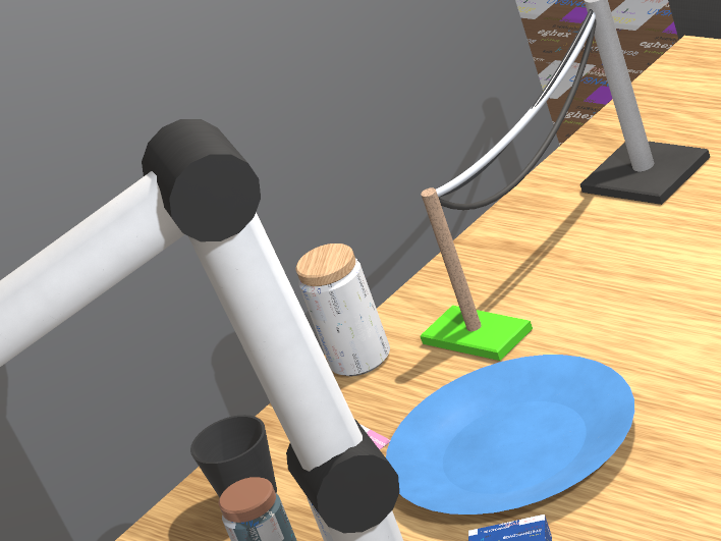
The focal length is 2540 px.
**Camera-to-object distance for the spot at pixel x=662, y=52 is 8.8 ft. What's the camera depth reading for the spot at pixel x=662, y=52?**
The depth is 8.8 ft.

